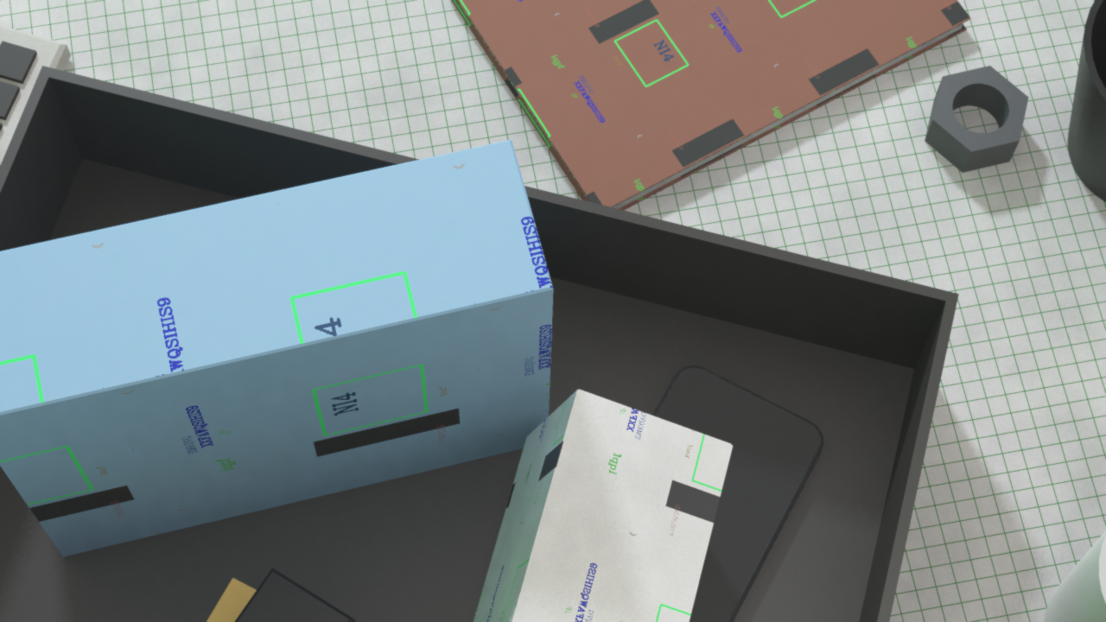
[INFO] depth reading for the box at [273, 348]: 71.8 cm
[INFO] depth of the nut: 93.4 cm
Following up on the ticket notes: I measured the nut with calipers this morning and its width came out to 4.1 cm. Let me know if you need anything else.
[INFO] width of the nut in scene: 4.1 cm
